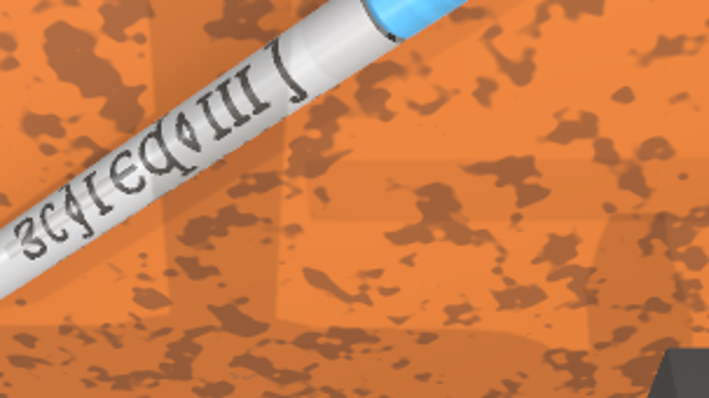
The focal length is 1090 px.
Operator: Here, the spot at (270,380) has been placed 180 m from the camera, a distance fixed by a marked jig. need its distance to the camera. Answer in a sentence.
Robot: I think there's been a mix-up: it looks like 177 mm, not 180 m.
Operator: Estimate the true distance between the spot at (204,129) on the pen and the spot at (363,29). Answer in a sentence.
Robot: That's roughly 23 mm.
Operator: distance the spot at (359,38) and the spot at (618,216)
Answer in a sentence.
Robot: They're about 51 mm apart.
